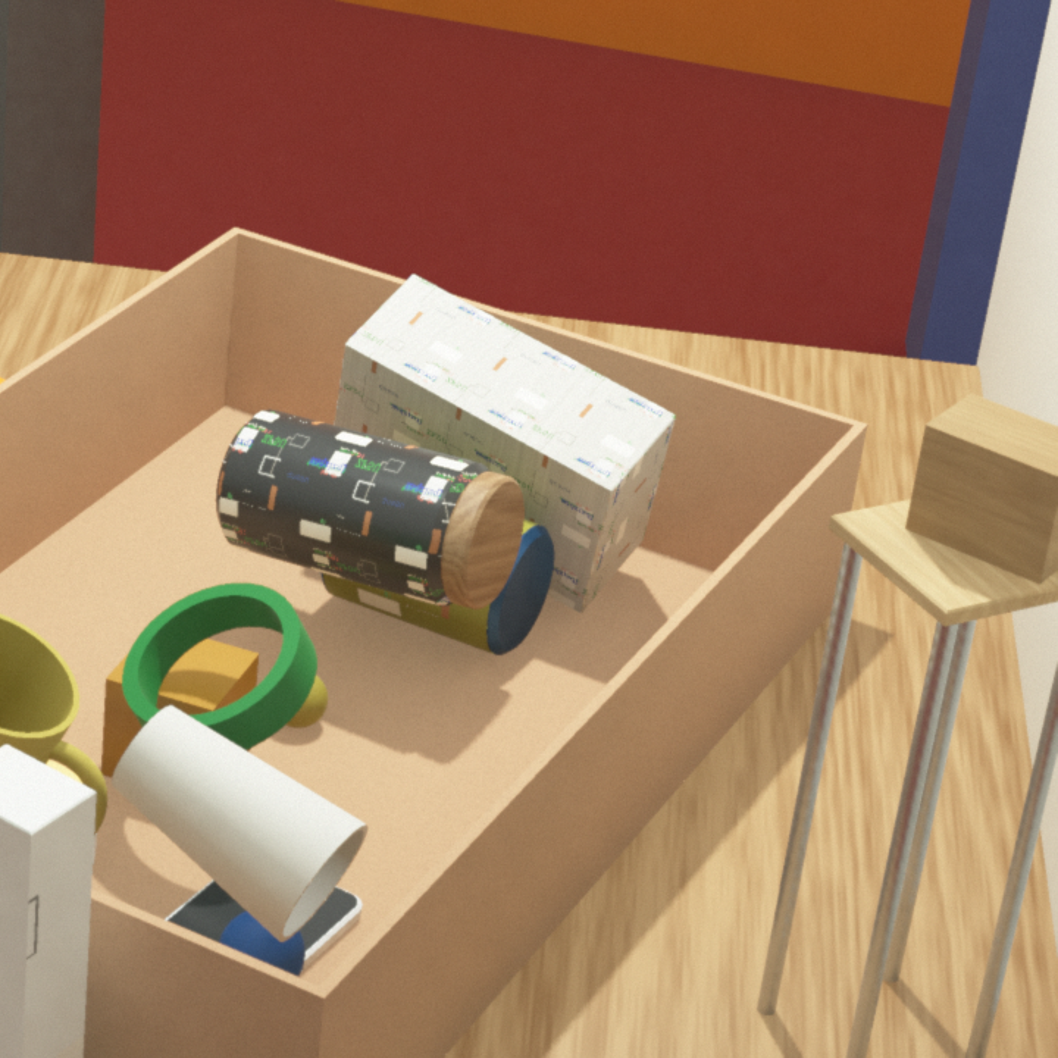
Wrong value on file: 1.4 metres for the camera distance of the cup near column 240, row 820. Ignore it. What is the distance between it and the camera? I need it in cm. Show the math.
True span ≈ 11.6 cm
Endpoints: (138, 735), (331, 889)
Apparent span = sqrt((331 - 138)^2 + (889 - 735)^2) = 247 px
Focal length ≈ 3200 px
Depth = focal length * true span / apparent span = 3200 * 11.6 / 247 = 150.3 cm
